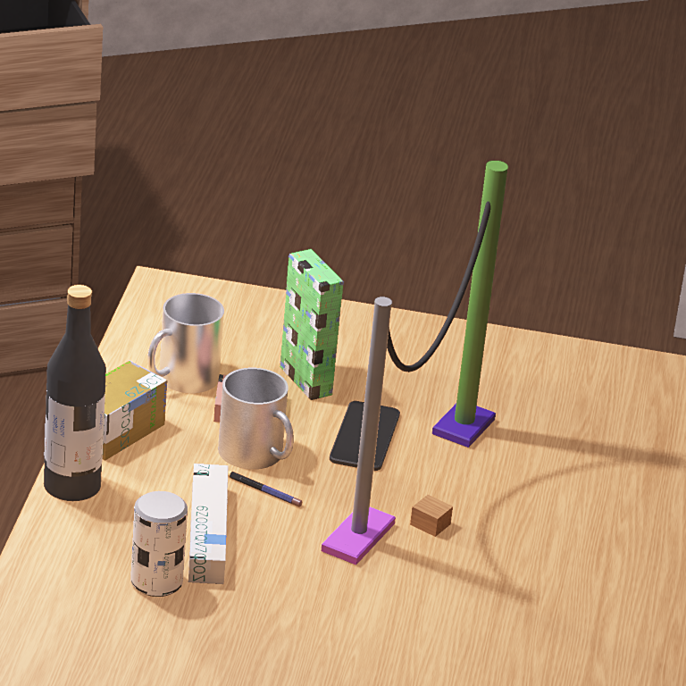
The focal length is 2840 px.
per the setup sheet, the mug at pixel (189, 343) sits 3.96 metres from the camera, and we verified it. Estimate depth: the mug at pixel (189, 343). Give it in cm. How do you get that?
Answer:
Distance from the camera = 396.0 cm (as stated)
There's nothing to calculate: the depth is 396.0 cm.
